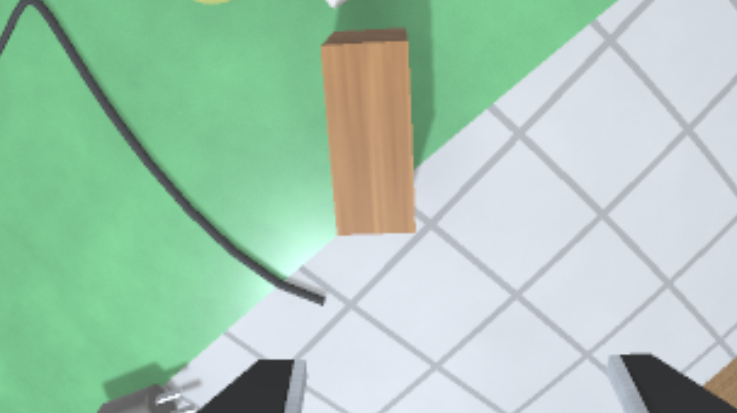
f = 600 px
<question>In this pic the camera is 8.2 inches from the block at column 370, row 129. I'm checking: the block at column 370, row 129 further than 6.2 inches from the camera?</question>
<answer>yes</answer>
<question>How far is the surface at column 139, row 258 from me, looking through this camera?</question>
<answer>approximately 11.2 inches</answer>
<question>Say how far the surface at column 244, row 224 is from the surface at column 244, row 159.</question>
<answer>approximately 1.3 inches</answer>
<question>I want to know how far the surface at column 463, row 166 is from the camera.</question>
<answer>approximately 10.2 inches</answer>
